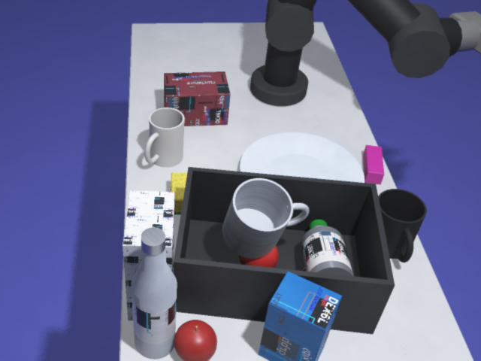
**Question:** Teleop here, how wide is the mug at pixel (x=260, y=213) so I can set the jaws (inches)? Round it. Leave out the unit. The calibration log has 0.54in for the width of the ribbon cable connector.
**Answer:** 5

